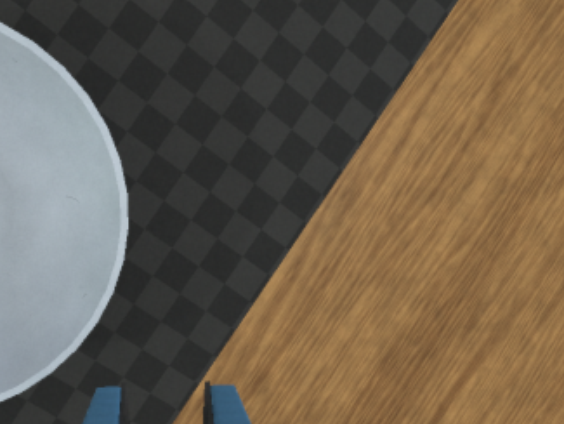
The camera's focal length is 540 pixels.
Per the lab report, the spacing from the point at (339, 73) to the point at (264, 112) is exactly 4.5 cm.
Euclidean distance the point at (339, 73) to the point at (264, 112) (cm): 4.5
